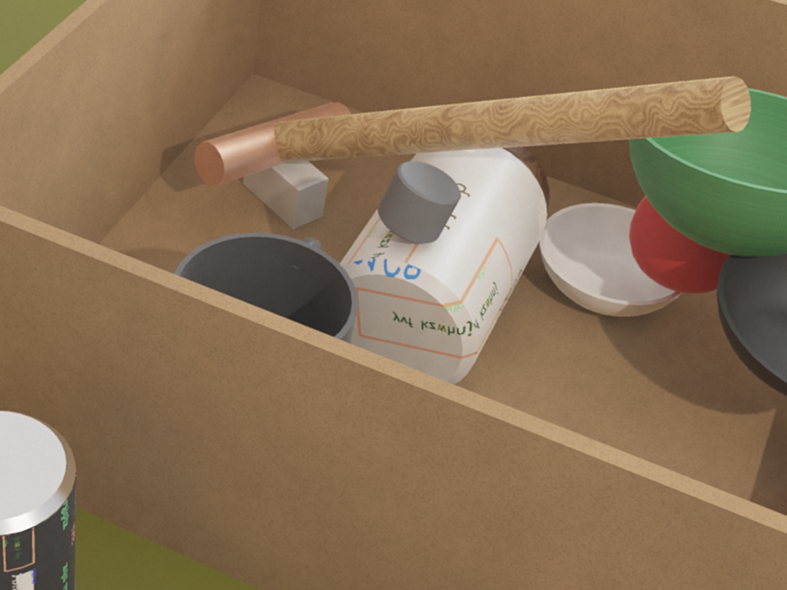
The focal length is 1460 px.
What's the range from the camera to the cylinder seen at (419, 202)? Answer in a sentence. Its depth is about 738 millimeters.
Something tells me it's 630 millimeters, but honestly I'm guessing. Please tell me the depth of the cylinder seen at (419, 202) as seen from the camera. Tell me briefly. Roughly 738 millimeters.
